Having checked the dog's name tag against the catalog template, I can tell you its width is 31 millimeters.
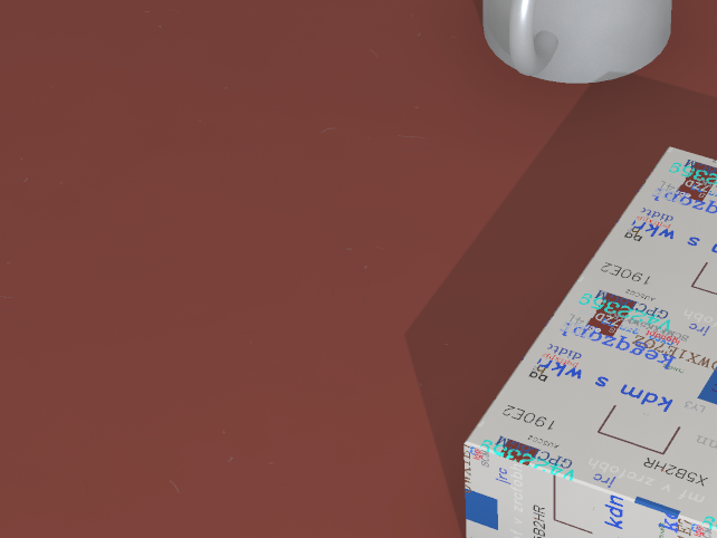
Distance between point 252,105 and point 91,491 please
222 millimeters

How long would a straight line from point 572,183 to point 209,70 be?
169 millimeters

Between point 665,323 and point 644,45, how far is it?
221 millimeters

